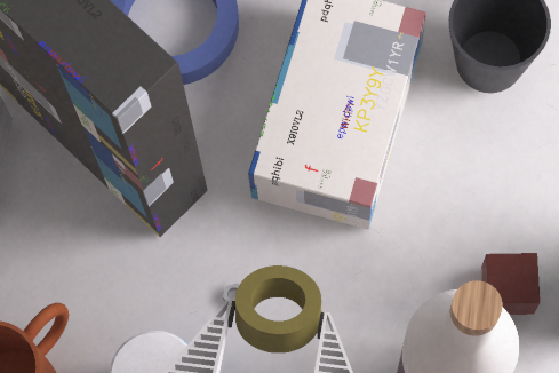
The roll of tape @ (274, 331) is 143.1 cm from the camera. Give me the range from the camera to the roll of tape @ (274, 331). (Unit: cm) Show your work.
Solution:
Distance from the camera ≈ 143.1 cm (your figure)
So the depth is 143.1 cm.
